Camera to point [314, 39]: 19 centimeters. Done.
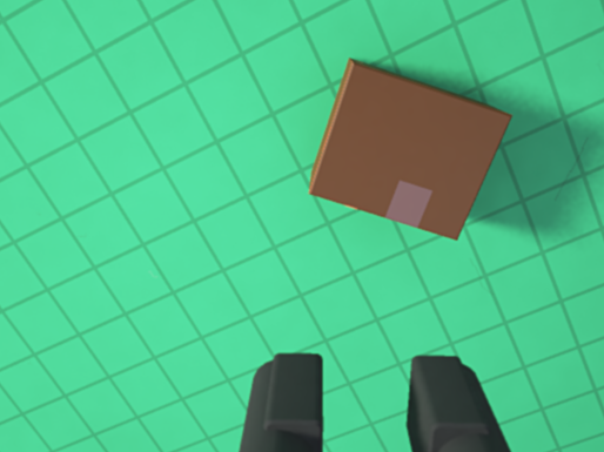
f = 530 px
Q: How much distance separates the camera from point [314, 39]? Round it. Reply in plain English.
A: In camera coordinates, point [314, 39] has a depth of 19 centimeters.
